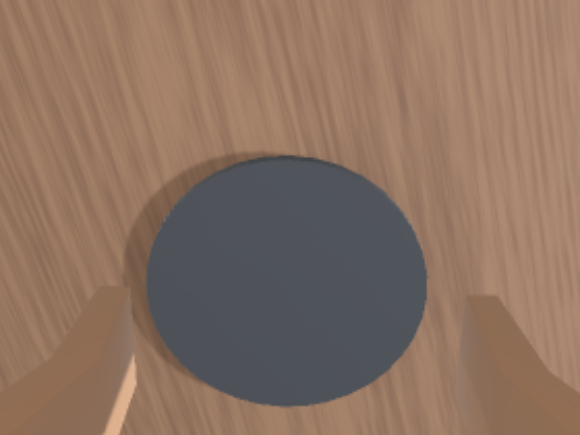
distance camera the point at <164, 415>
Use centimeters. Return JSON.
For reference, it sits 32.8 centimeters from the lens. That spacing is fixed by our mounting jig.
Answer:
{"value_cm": 32.8}
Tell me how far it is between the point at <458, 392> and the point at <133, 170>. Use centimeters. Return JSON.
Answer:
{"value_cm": 15}
